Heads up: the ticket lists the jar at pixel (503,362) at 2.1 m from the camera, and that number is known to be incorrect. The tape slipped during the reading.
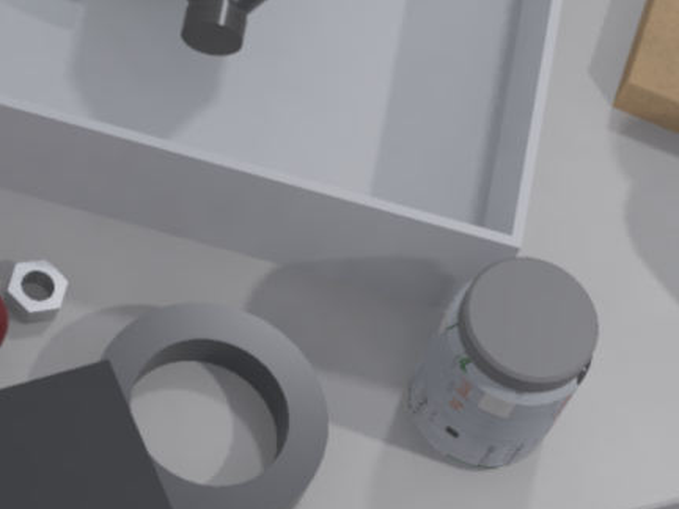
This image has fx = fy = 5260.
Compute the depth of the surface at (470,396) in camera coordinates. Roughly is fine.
2.4 m
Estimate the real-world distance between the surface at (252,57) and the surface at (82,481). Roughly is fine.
0.3 m
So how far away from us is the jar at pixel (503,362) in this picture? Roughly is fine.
2.4 m
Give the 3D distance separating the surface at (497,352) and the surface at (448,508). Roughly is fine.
0.1 m
